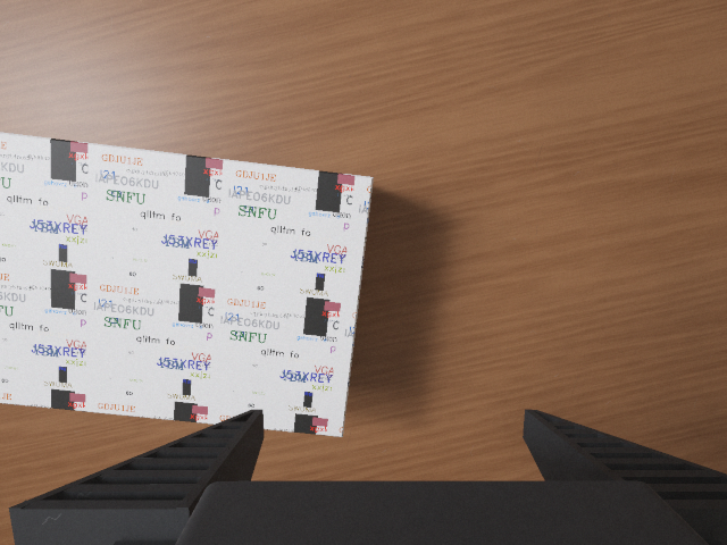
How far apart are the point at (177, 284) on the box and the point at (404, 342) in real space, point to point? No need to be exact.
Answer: 0.14 m
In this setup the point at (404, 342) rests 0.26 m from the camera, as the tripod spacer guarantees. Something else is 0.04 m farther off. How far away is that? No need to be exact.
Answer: 0.3 m
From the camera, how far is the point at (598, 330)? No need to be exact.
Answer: 0.26 m
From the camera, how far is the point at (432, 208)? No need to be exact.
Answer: 0.25 m
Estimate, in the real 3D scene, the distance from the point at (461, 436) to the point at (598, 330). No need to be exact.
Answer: 0.11 m
